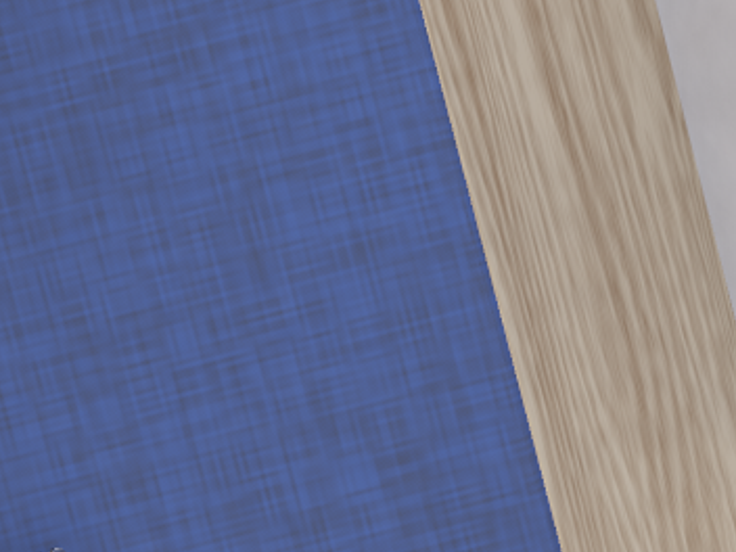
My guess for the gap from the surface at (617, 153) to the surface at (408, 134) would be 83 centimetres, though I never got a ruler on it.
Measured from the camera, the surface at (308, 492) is 22 centimetres away.
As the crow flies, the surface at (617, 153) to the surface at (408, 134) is 76 centimetres.
